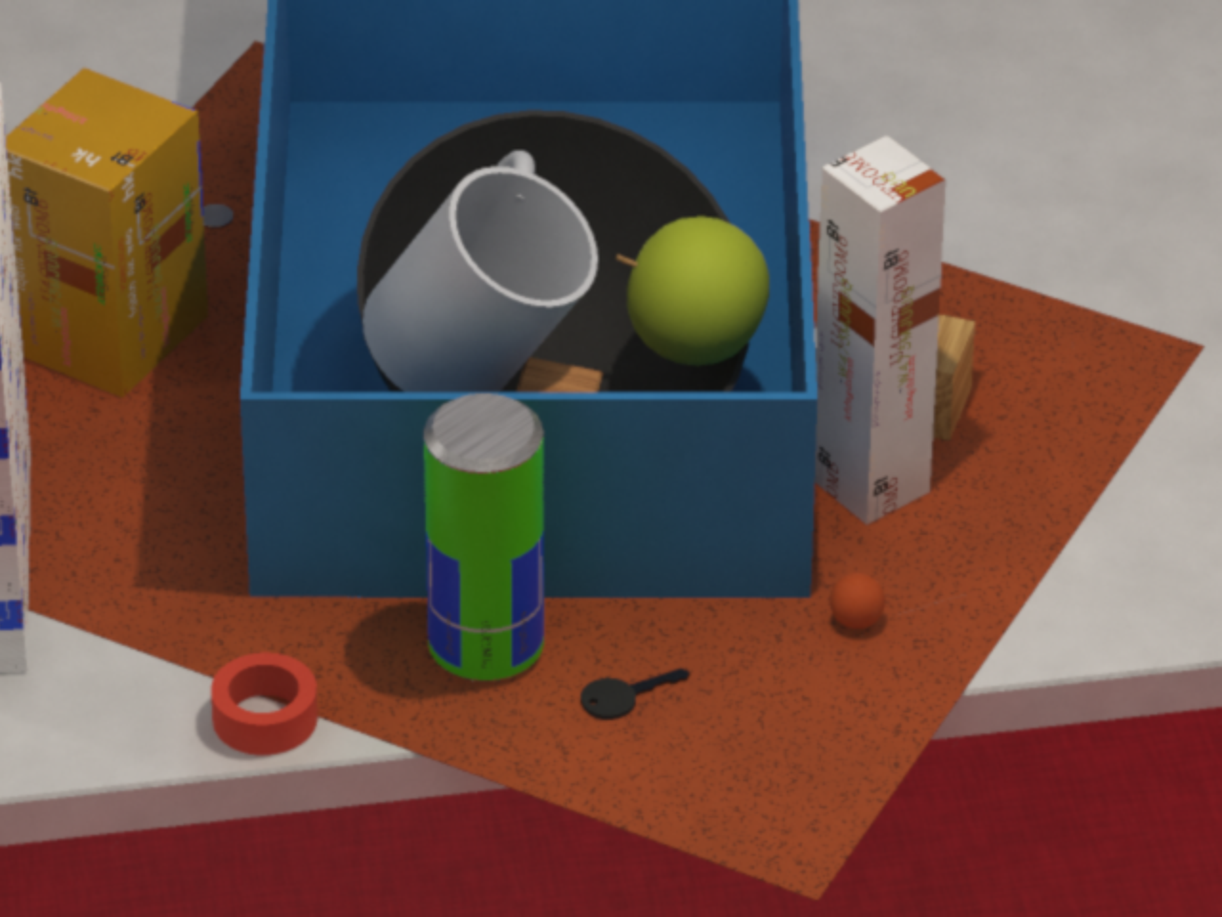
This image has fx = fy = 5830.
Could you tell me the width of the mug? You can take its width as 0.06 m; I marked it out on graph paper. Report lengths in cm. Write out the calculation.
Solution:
True size ≈ 6.0 cm (from the question)
Answer: 6.0 cm
